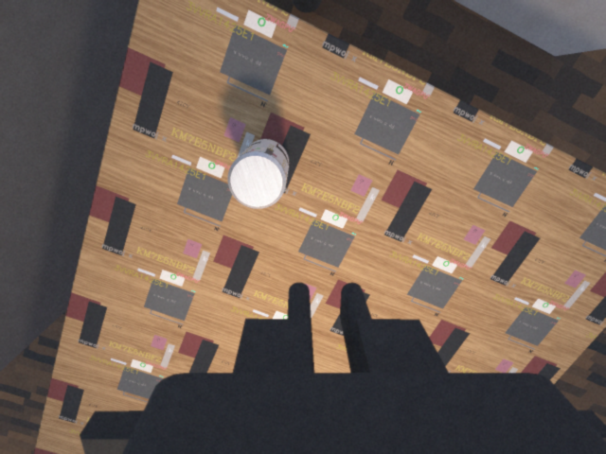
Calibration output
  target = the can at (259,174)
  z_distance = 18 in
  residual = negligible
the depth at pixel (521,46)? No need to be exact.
48 in
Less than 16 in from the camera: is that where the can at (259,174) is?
no
